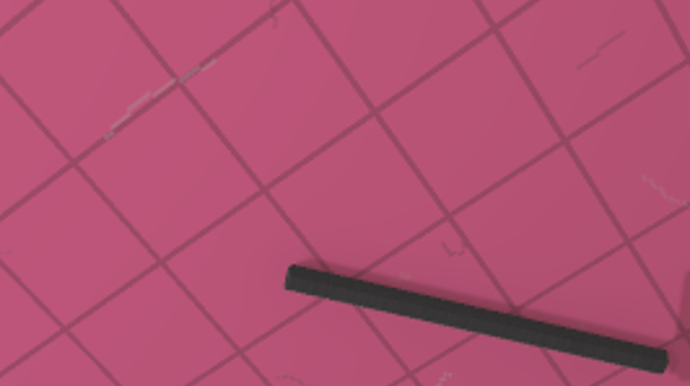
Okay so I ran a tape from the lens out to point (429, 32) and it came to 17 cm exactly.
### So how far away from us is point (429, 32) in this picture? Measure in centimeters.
17 cm

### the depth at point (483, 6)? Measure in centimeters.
Approximately 16.9 cm

